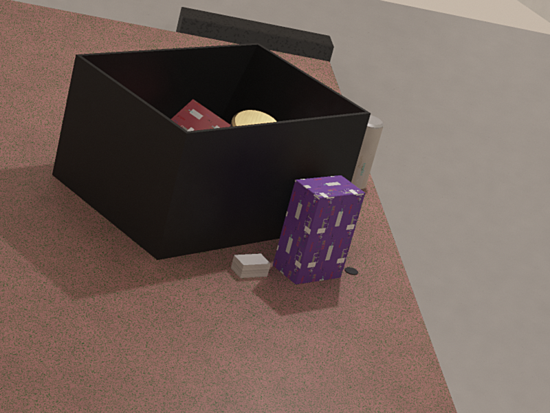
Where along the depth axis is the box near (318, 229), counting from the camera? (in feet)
8.1 feet.
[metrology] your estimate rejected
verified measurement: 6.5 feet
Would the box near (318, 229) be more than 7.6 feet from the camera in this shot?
No.
